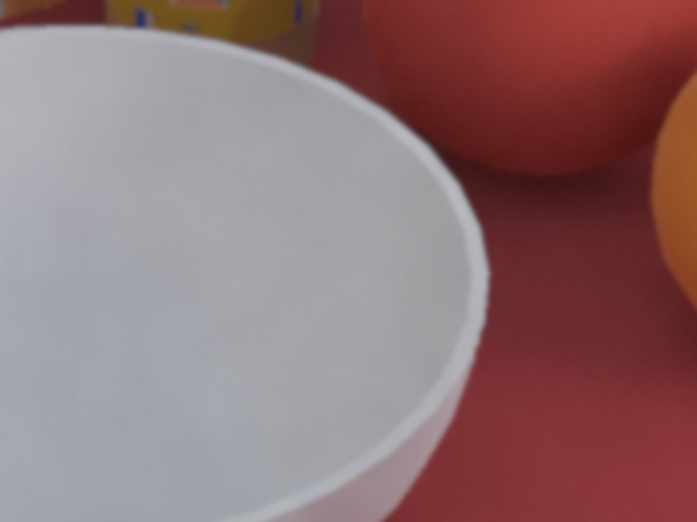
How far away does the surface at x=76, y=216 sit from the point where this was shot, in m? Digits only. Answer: 0.7
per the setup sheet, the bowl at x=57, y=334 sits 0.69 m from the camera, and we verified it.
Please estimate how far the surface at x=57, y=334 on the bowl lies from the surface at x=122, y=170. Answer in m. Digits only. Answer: 0.04
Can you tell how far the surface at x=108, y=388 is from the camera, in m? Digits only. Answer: 0.68
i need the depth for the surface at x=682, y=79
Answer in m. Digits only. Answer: 0.72
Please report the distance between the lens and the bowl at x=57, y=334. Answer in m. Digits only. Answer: 0.69
